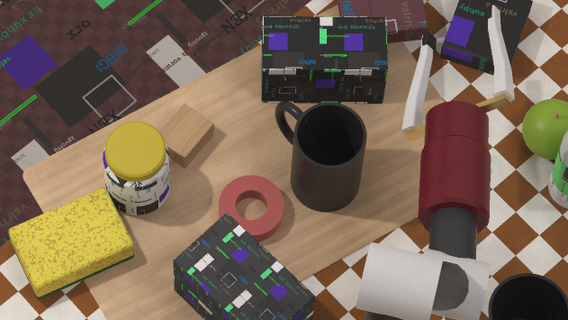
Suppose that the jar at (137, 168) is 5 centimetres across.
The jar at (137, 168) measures 5 centimetres across.
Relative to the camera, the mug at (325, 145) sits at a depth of 182 centimetres.
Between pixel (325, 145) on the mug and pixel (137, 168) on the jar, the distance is 17 centimetres.
